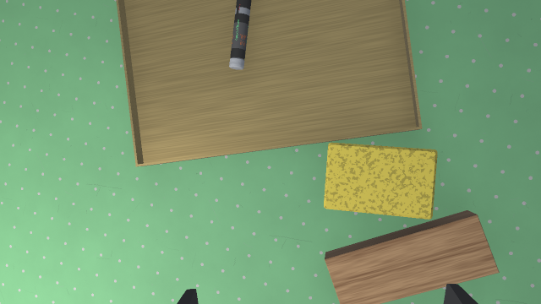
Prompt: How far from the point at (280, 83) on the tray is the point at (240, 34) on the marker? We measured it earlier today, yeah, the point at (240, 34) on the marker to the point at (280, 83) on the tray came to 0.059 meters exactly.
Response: 0.059 meters

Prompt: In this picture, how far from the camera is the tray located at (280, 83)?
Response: 0.348 meters

